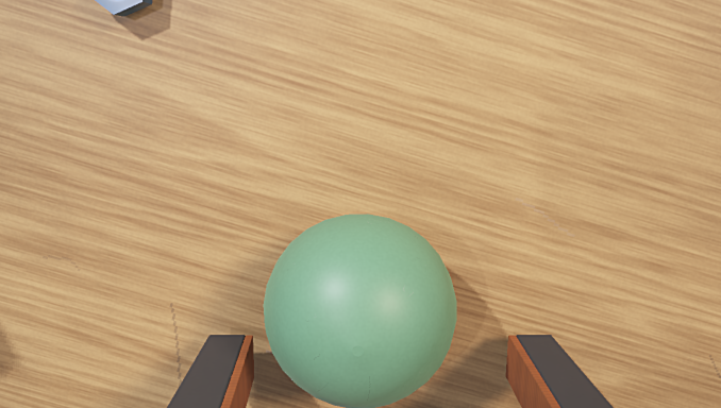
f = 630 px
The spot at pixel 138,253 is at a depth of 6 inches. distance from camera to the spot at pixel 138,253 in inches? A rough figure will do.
6 inches
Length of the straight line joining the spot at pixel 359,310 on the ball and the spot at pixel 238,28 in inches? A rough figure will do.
Approx. 3 inches
